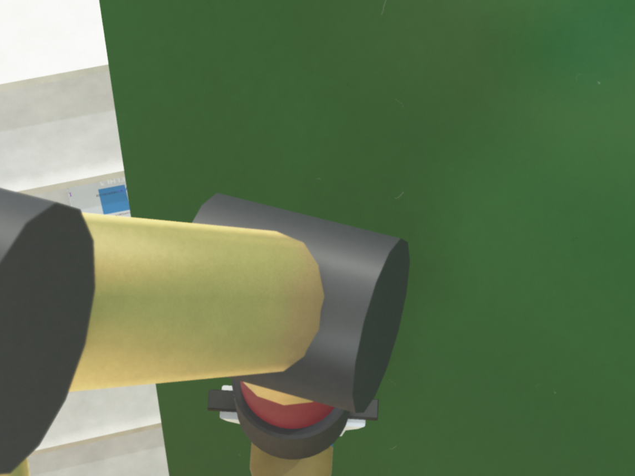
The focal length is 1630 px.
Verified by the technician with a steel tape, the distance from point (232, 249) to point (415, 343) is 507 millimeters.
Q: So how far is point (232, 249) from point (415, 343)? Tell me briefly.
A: From what you told me, 507 millimeters.
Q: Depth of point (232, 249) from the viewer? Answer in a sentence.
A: It's 526 millimeters away.
